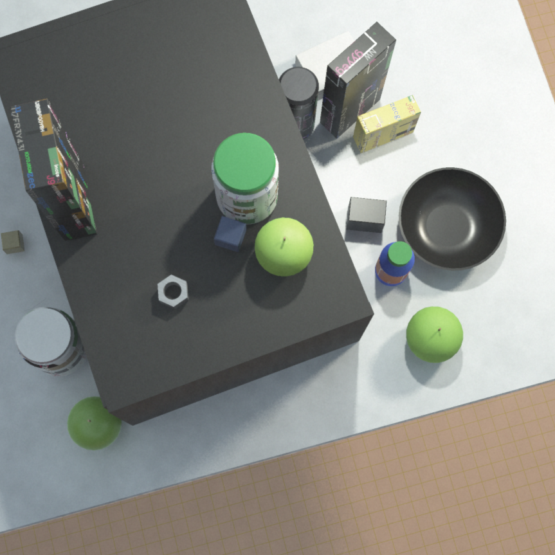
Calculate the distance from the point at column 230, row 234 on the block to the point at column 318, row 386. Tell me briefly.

I'd say 11.3 inches.

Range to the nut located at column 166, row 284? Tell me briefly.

Somewhere near 43.4 inches.

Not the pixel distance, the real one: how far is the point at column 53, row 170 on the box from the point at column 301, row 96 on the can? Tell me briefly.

approx 15.7 inches

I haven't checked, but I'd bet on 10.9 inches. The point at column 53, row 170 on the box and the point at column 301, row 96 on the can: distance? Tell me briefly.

roughly 15.7 inches

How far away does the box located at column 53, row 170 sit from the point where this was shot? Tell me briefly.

Maybe 37.3 inches.

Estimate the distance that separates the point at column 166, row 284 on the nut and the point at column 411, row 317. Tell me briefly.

Straight line: 14.5 inches.

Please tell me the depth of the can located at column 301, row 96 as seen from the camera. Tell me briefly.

It's 48.5 inches away.

